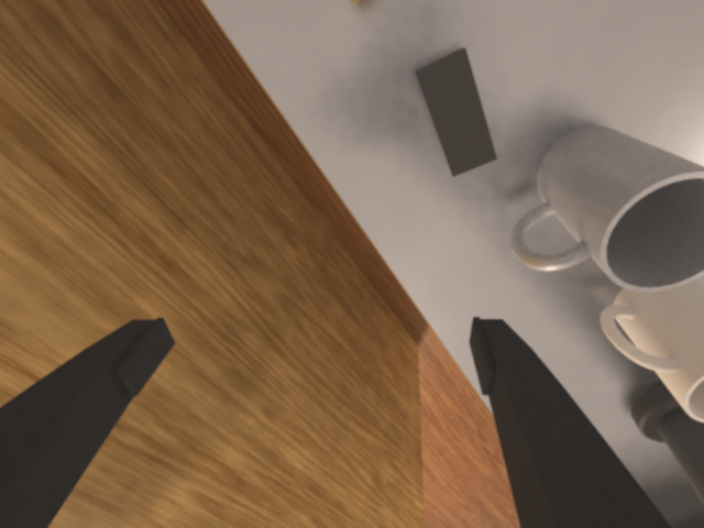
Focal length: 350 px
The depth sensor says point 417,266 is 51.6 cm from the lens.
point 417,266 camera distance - 51.6 cm
